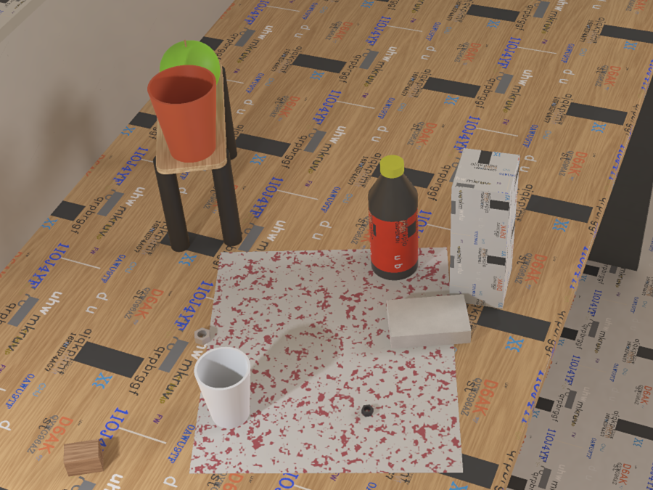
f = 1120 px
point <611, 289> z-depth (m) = 2.45
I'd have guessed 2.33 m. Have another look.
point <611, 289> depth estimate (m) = 2.45
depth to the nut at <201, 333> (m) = 1.45
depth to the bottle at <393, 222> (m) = 1.43
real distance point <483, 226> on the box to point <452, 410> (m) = 0.22
